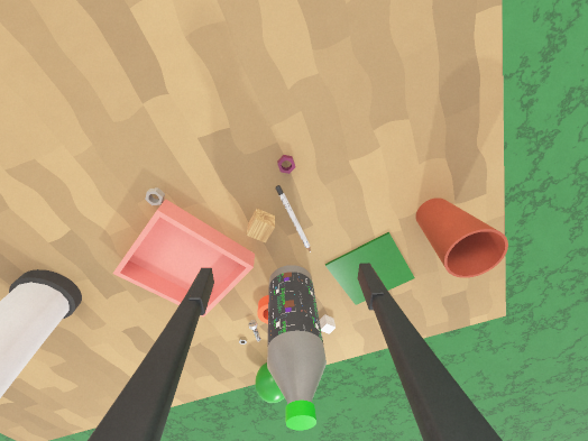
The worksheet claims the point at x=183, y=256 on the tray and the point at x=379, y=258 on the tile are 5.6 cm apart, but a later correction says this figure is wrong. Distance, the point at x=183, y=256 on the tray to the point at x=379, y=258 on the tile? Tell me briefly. Roughly 29.1 cm.
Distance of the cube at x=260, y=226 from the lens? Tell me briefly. The depth is 34.3 cm.
